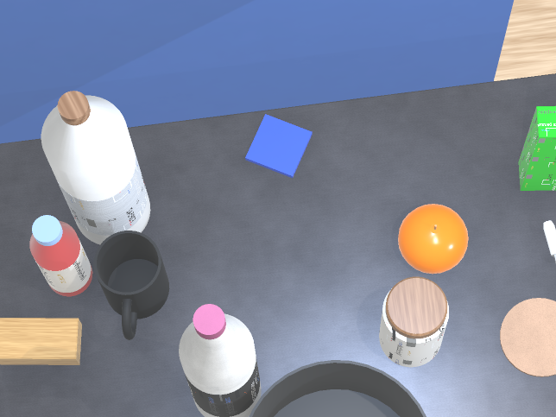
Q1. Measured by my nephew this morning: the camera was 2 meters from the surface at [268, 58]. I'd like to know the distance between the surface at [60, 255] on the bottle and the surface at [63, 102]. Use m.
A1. A straight line from the surface at [60, 255] on the bottle to the surface at [63, 102] would be 0.17 meters long.

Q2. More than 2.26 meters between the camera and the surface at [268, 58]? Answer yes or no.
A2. No

